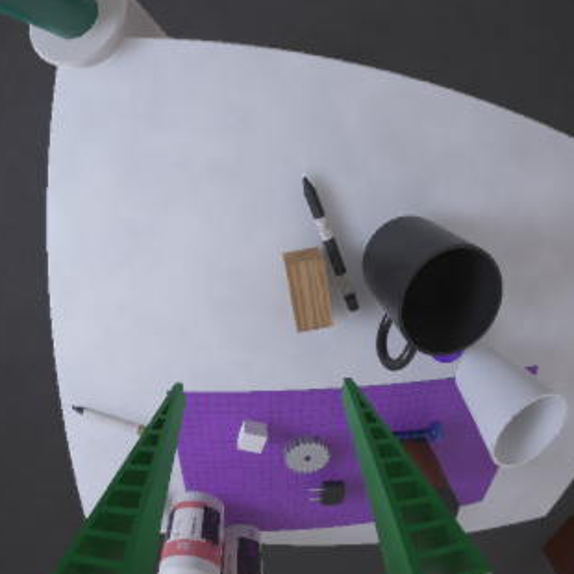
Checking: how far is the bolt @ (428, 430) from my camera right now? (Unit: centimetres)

41.4 centimetres.

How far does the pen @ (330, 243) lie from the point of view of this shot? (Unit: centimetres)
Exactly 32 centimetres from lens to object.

32 centimetres.

